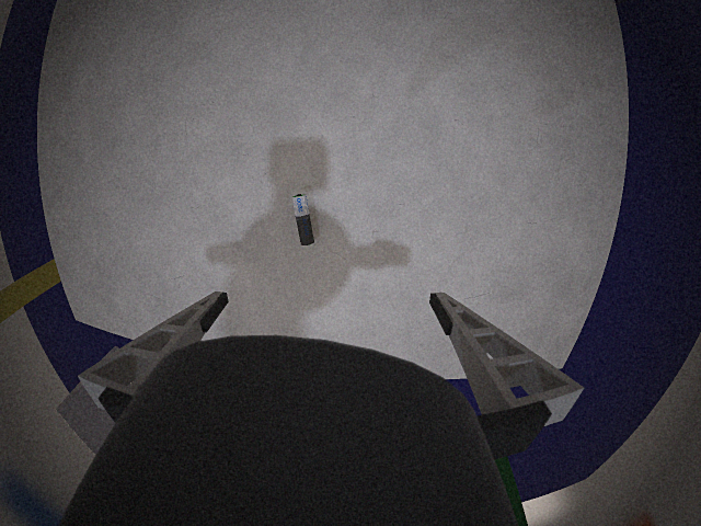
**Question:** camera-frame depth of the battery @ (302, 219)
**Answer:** Depth: 263 mm.

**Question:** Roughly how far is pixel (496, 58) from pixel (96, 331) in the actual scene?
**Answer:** Straight line: 2852 mm.

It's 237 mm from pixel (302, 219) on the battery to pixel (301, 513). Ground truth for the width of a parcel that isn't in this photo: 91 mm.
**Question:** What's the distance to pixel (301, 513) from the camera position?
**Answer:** The camera is 14 mm from pixel (301, 513).

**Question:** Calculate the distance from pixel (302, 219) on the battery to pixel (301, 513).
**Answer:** It comes to 237 mm.

